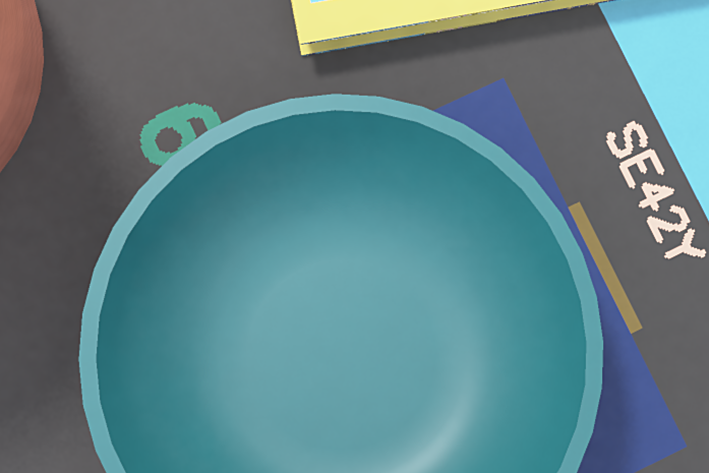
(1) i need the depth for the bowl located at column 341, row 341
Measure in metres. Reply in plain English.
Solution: The distance between the lens and the bowl located at column 341, row 341 is 0.245 m.
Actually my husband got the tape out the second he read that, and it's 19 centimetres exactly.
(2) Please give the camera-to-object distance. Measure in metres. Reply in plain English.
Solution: The distance between the lens and the bowl located at column 341, row 341 is 0.19 m.
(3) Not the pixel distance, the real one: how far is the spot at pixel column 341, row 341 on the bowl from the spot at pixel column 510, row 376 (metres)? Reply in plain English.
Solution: The vector from the spot at pixel column 341, row 341 on the bowl to the spot at pixel column 510, row 376 has a length of 0.026 m.
